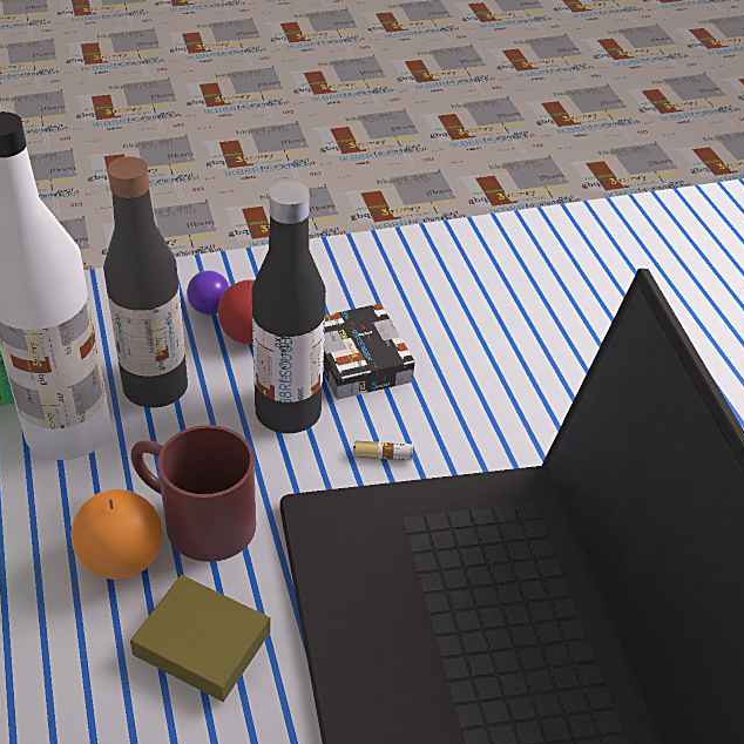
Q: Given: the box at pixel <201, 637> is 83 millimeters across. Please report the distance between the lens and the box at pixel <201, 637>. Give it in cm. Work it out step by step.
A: Actual size ~ 8.3 cm (your figure)
Edges: (152, 610), (249, 661)
Apparent size = sqrt((249 - 152)**2 + (661 - 610)**2) = 110 px
Focal length ~ 1060 px
Distance = focal length * actual size / apparent size = 1060 * 8.3 / 110 = 80.0 cm
